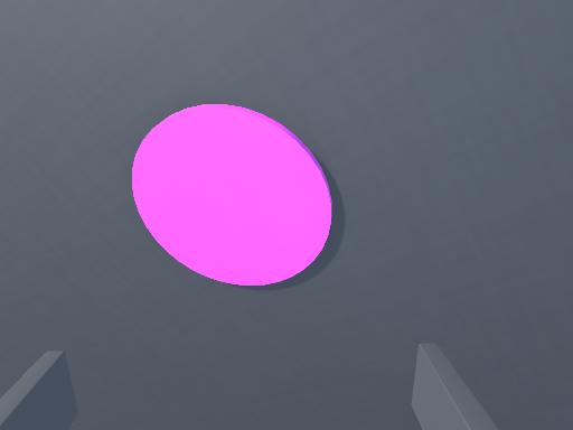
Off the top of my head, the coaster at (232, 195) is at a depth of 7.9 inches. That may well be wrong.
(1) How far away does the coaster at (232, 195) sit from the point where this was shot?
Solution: Around 6.5 inches
